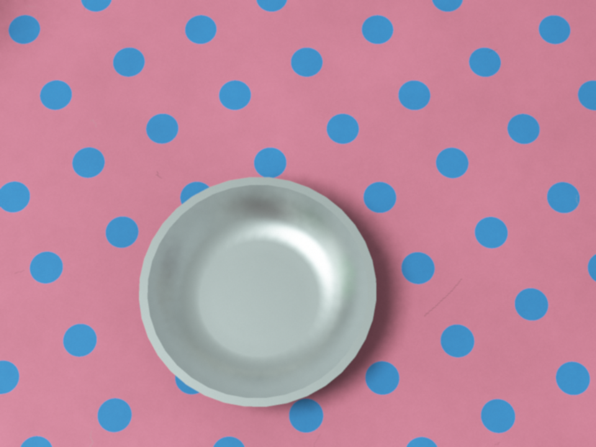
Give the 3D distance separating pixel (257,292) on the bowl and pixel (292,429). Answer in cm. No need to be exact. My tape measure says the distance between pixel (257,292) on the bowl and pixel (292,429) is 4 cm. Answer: 4 cm
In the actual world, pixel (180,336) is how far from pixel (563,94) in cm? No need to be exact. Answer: 14 cm
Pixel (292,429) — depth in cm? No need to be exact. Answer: 42 cm
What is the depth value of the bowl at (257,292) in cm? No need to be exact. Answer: 42 cm
